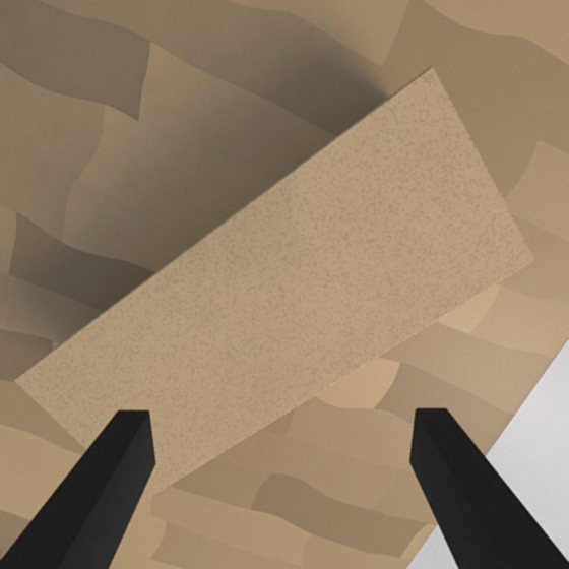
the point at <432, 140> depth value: 14.5cm
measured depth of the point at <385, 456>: 25.9cm
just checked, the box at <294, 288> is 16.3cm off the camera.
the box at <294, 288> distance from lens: 16.3cm
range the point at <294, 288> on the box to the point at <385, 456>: 17.2cm
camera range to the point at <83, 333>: 16.9cm
